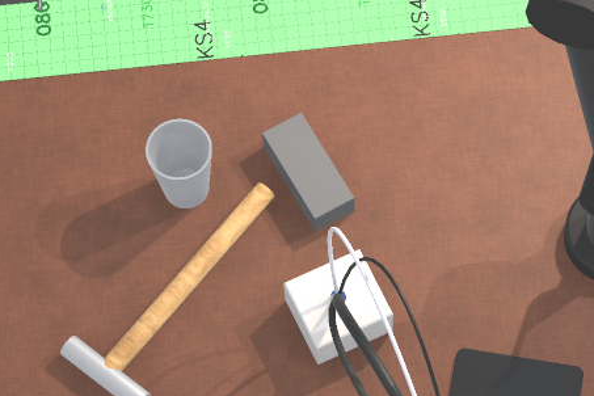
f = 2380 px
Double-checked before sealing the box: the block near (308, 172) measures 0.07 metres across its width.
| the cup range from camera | 3.43 metres |
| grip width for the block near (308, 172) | 0.07 metres |
